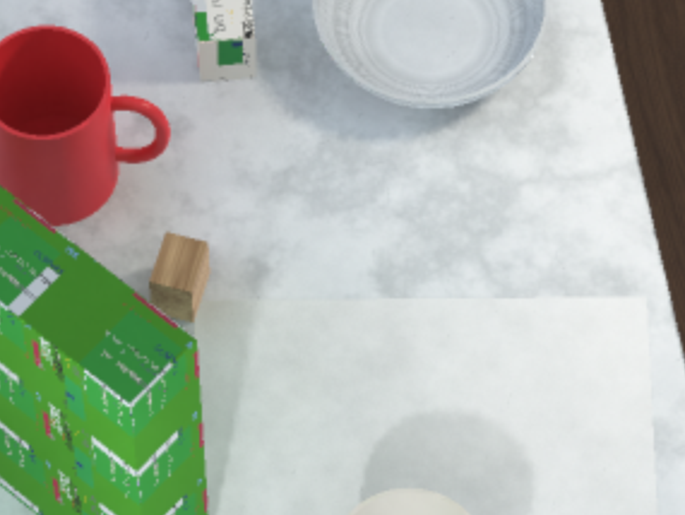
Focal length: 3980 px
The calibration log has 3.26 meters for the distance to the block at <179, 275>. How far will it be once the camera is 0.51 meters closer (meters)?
2.75 meters
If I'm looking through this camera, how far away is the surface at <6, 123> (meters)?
3.36 meters
